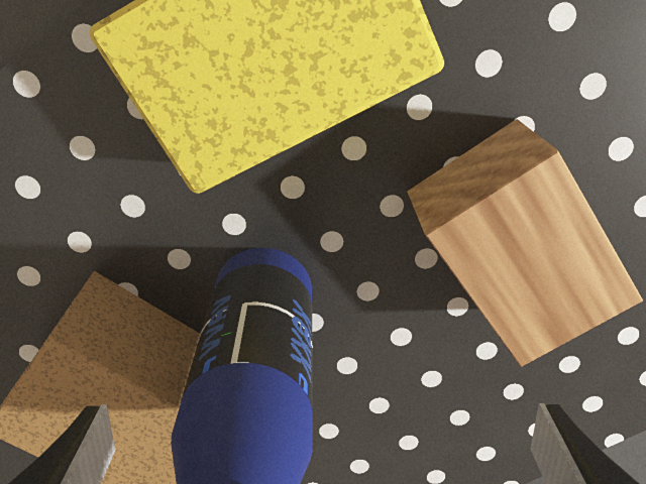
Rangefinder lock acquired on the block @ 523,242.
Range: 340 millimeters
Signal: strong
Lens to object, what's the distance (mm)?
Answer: 340 millimeters, as you mentioned.
